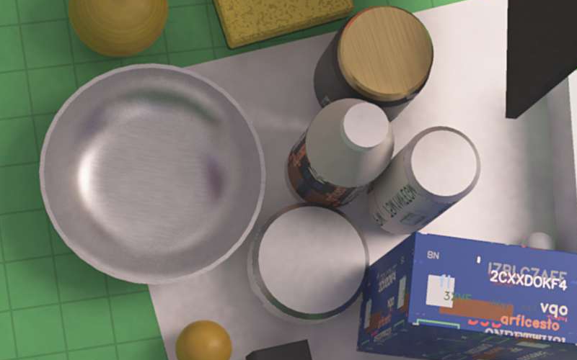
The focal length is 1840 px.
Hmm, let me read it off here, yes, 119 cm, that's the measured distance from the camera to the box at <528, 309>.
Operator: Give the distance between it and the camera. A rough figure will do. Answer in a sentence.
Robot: The distance from the camera to the box at <528, 309> is 119 cm.
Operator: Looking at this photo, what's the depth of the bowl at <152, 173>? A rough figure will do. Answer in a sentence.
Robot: The range from the camera to the bowl at <152, 173> is 133 cm.
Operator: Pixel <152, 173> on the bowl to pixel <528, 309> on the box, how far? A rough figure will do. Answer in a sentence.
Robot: In the real scene, pixel <152, 173> on the bowl and pixel <528, 309> on the box are separated by 30 cm, point to point.
